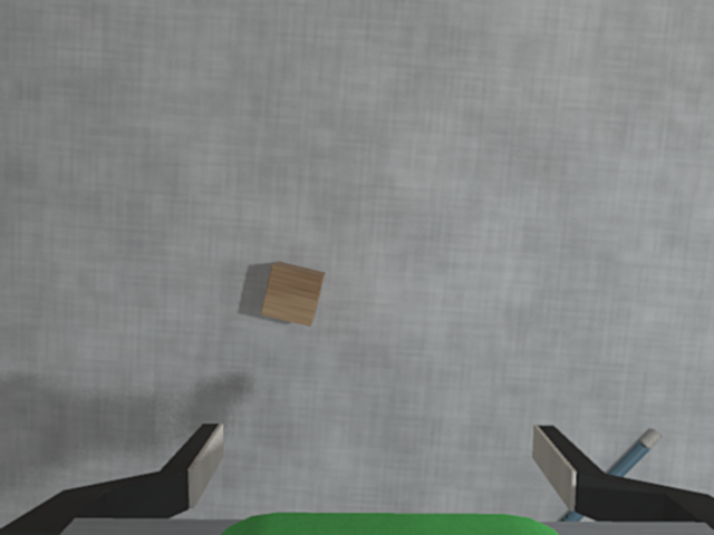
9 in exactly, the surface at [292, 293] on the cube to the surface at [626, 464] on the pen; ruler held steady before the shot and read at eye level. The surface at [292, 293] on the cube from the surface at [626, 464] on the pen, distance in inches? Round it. 9 in
